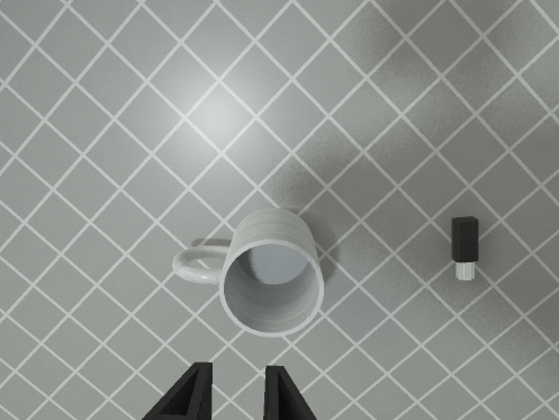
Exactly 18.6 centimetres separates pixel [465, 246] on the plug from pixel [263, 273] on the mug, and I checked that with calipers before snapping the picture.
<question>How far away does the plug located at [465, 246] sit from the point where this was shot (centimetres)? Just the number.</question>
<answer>43.4</answer>
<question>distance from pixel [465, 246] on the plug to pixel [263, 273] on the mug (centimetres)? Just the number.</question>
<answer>18.6</answer>
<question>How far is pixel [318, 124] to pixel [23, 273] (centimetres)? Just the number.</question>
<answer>32.2</answer>
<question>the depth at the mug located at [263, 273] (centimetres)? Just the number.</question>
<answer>45.1</answer>
